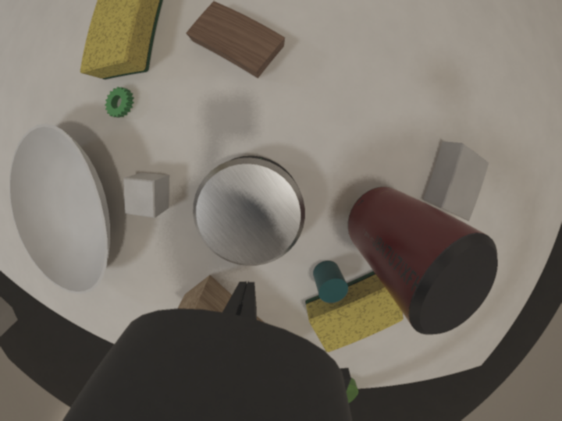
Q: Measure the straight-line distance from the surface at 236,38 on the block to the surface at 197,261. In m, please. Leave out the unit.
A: 0.201
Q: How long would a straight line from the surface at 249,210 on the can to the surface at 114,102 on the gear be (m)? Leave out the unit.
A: 0.166
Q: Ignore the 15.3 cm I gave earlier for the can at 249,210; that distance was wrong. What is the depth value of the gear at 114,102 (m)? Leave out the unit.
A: 0.163
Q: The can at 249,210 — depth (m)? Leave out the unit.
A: 0.166
